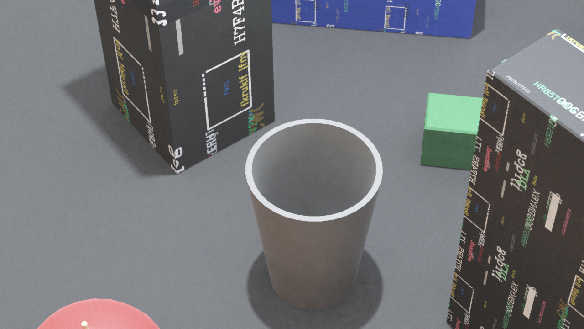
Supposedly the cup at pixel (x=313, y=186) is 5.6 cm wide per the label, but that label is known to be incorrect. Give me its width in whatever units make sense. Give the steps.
Distance ≈ 54.1 cm
Edges: (251, 197), (368, 227)
Span in pixels = √((368 − 251)² + (227 − 197)²) = 121 px
Focal length ≈ 1140 px
Real span = distance × span in pixels ÷ focal length = 54.1 × 121 ÷ 1140 = 5.7 cm
